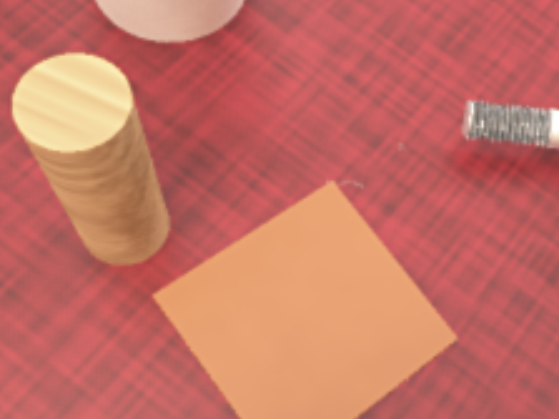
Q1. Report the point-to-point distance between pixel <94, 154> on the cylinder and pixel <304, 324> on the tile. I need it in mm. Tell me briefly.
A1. About 81 millimetres apart.

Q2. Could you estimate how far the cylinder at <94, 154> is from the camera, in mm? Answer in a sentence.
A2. I'd estimate 196 millimetres.

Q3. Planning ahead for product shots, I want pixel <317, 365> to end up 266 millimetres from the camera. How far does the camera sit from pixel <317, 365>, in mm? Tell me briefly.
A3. About 243 millimetres.

